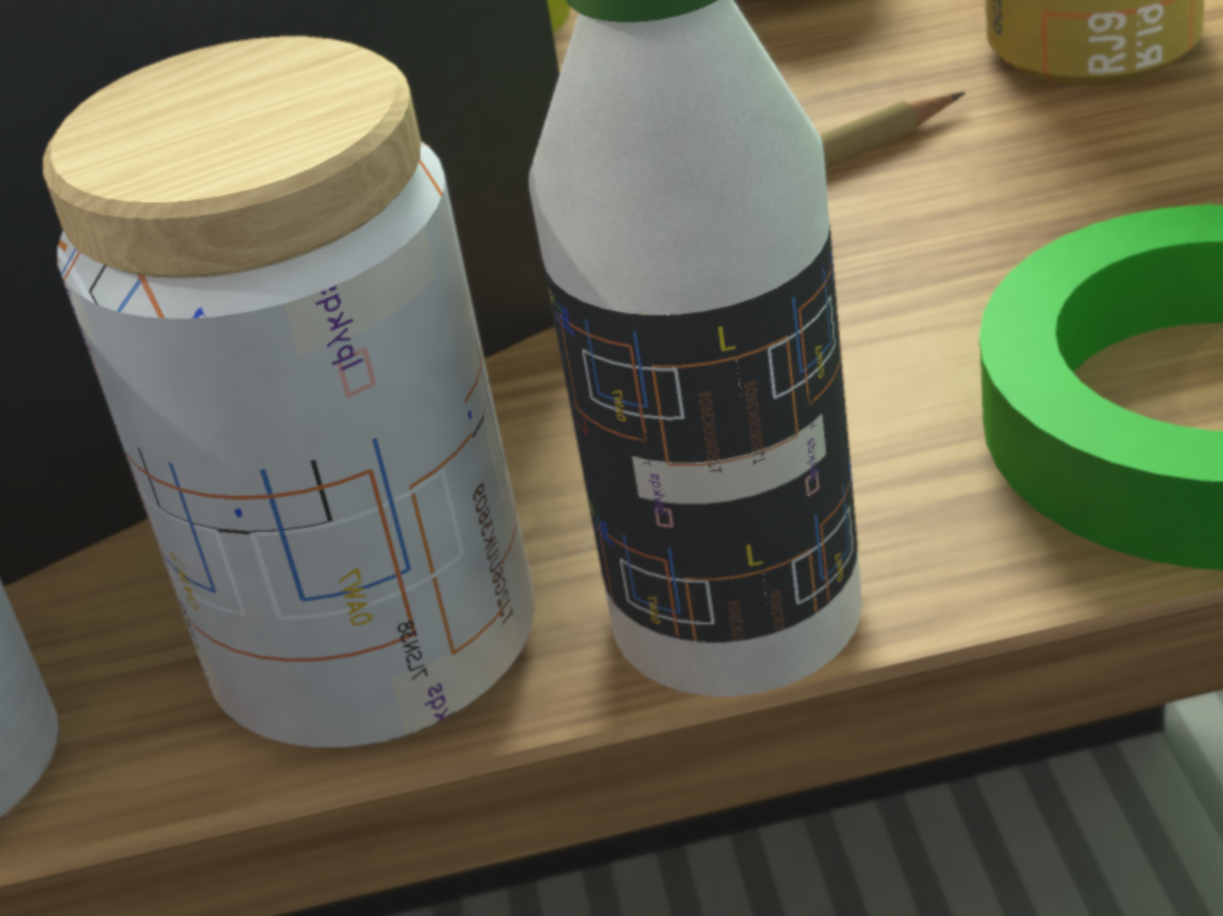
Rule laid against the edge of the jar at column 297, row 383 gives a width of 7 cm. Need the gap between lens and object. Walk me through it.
Real size ≈ 7.0 cm (from the question)
Edge pixels: (126, 454), (475, 329)
Apparent size = √((475 − 126)² + (454 − 329)²) = 371 px
Focal length ≈ 1940 px
Depth = focal length × real size ÷ apparent size = 1940 × 7.0 ÷ 371 = 36.6 cm
